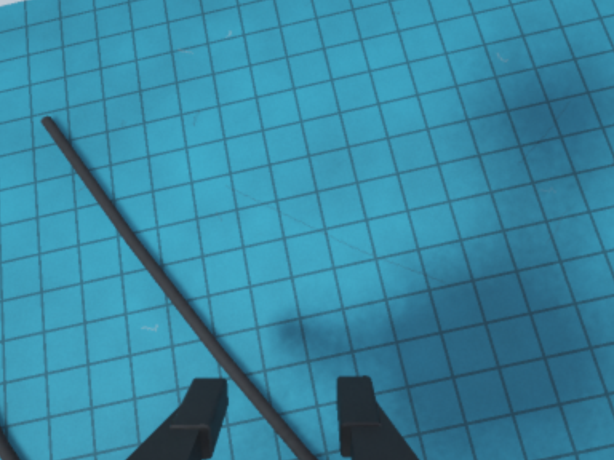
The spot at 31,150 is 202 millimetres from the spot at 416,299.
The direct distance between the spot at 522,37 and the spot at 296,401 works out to 203 millimetres.
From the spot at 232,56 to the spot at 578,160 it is 173 millimetres.
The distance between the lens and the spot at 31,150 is 283 millimetres.
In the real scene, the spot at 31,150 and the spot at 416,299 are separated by 202 millimetres, point to point.
